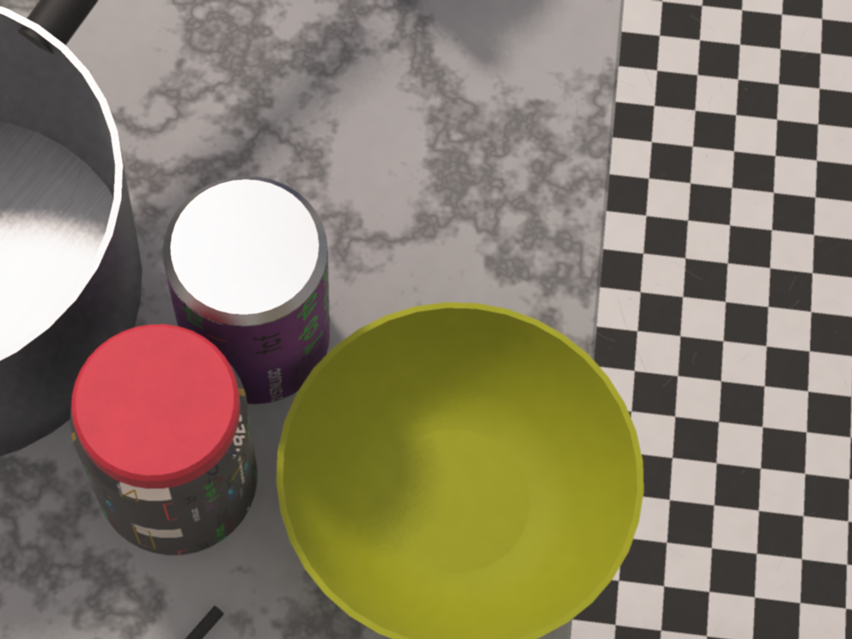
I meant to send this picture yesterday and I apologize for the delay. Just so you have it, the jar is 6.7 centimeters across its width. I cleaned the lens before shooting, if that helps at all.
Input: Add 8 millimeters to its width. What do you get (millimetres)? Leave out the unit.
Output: 75
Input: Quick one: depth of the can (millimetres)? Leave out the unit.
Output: 727
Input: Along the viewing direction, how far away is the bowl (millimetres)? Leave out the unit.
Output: 796
